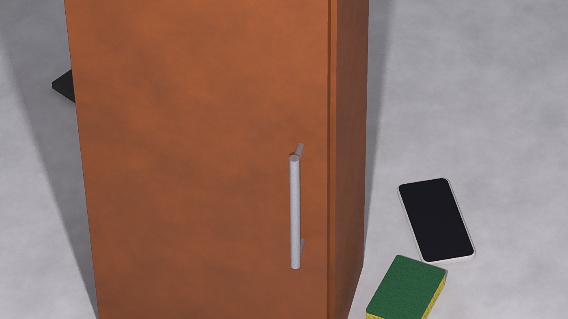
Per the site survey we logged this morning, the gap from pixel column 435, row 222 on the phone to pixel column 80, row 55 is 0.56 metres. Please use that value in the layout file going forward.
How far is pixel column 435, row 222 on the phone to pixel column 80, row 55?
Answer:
0.56 metres.
